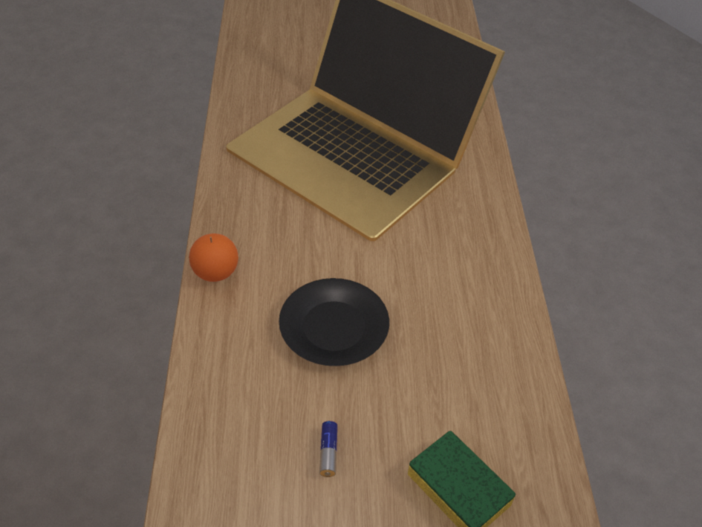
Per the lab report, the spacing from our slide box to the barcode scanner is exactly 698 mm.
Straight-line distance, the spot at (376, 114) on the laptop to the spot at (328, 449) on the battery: 688 mm.
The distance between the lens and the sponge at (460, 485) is 964 mm.
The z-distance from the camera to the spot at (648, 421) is 2116 mm.
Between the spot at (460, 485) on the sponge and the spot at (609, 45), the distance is 2803 mm.
